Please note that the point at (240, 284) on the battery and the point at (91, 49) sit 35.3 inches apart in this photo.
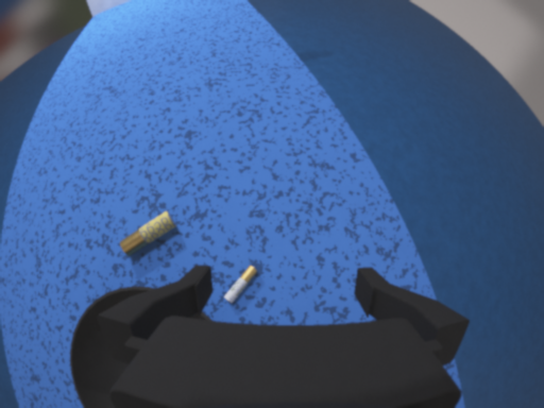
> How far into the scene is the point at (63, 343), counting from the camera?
~8.2 inches.
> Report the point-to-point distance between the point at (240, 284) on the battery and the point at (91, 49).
35.3 inches.
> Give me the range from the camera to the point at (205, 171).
~13.1 inches.
